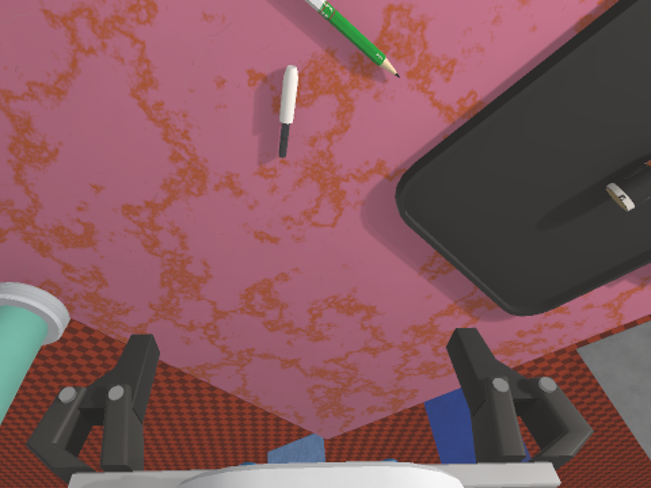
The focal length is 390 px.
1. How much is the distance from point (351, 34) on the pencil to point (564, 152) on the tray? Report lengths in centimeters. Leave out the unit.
20
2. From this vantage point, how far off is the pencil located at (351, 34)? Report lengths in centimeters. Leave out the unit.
25
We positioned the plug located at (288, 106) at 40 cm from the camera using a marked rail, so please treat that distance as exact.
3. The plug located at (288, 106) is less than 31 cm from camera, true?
no
